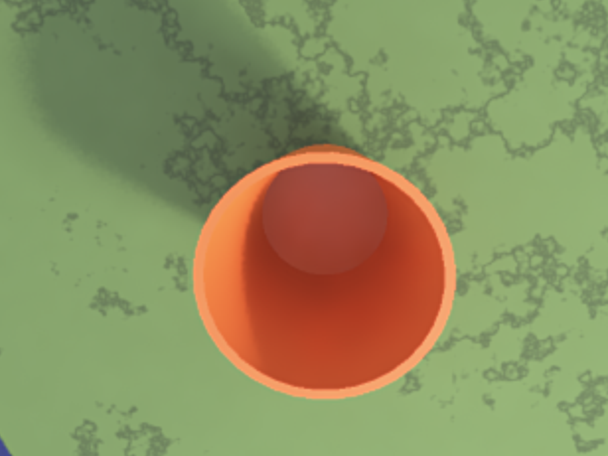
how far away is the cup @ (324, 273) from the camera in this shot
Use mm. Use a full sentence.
The camera sees the cup @ (324, 273) at a depth of 312mm.

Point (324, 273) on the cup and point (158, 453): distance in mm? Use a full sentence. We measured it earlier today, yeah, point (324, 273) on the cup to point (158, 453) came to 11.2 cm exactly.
The Euclidean distance from point (324, 273) on the cup to point (158, 453) measures 112mm.

